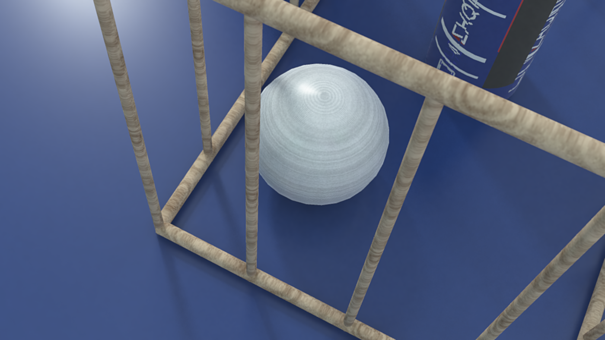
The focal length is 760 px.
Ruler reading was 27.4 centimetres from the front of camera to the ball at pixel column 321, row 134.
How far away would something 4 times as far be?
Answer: 109.6 centimetres
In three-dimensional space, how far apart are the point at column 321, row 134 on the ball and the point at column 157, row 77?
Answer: About 10.5 centimetres
